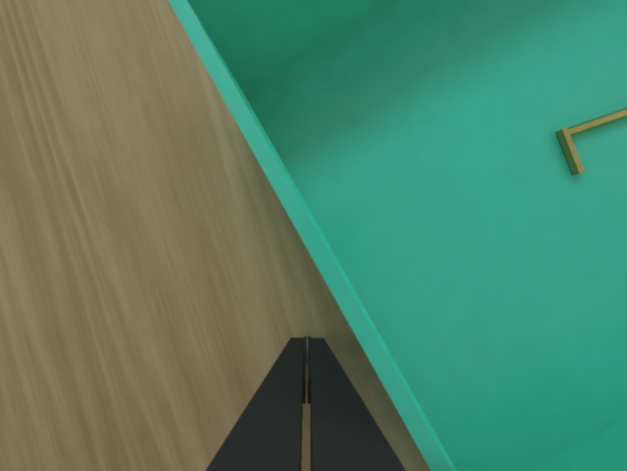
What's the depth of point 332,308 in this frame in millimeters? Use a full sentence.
Point 332,308 is at a depth of 120 millimetres.
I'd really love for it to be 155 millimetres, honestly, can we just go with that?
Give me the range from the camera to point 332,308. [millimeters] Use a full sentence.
Along the camera's viewing axis, point 332,308 is 120 millimetres out.
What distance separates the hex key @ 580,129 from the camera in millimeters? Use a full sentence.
Measured from the camera, the hex key @ 580,129 is 108 millimetres away.
